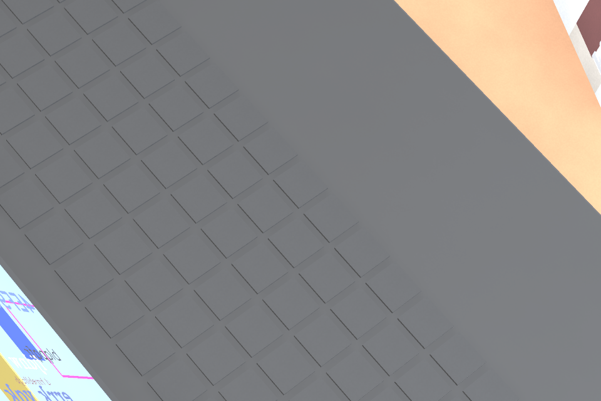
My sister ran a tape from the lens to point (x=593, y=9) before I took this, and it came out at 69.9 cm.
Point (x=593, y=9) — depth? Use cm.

69.9 cm

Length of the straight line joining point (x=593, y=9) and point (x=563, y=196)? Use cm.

around 8.8 cm

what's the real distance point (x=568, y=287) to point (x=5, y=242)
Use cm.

around 22.5 cm

